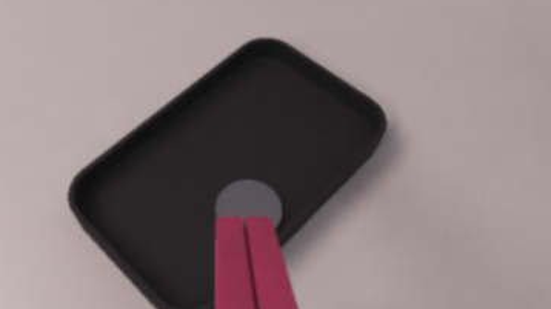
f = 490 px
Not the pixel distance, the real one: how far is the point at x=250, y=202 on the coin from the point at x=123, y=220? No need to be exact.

about 2 inches

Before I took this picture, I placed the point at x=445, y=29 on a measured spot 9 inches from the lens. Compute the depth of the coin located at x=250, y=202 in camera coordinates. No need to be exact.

about 7 inches

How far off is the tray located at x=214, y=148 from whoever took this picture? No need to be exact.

about 7 inches

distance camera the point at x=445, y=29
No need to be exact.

9 inches

